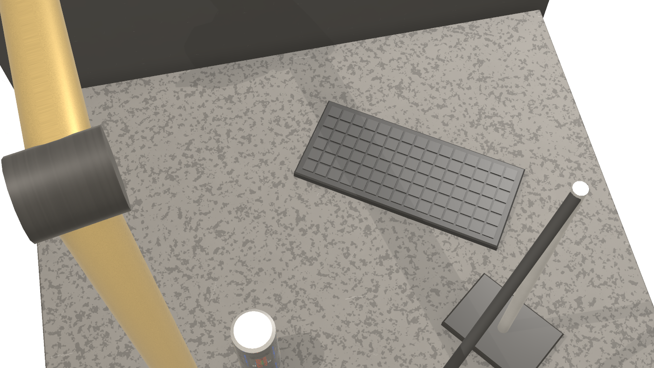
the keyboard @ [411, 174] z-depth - 128.4 centimetres
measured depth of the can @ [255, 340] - 105.7 centimetres
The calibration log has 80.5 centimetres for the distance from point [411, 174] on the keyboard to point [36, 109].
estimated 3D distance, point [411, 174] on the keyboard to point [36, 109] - 80.5 centimetres
